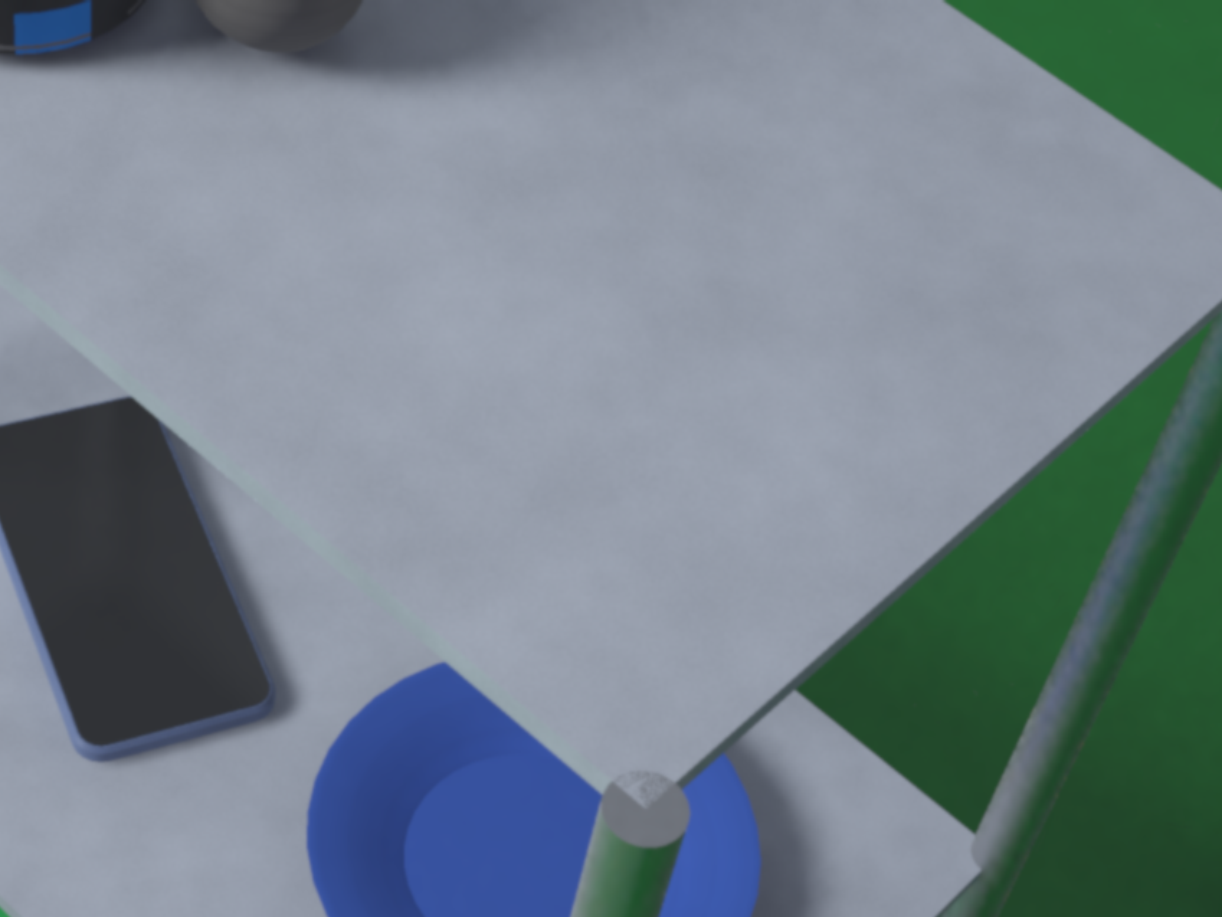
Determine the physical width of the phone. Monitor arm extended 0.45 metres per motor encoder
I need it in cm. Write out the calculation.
Depth: about 97.0 cm
Edges: (23, 610), (214, 539)
Apparent size = sqrt((214 - 23)^2 + (610 - 539)^2) = 204 px
Focal length: about 2820 px
True size = depth * apparent size / focal length = 97.0 * 204 / 2820 = 7.0 cm
